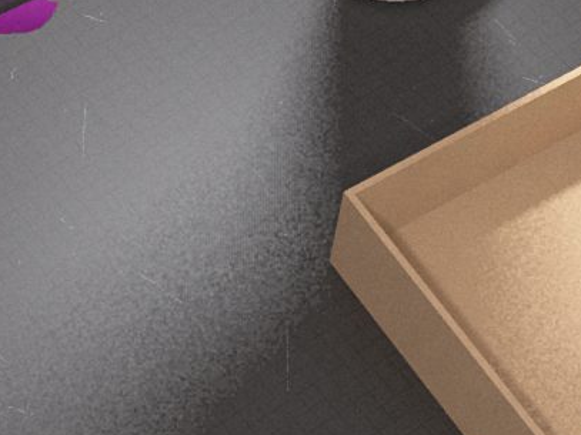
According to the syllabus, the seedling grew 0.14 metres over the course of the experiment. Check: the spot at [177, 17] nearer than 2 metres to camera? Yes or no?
yes

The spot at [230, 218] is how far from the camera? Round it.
The spot at [230, 218] sits about 1.5 metres away.

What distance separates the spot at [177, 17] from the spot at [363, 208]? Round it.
0.2 metres

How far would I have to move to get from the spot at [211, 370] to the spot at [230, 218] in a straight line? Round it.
The distance is about 0.1 metres.

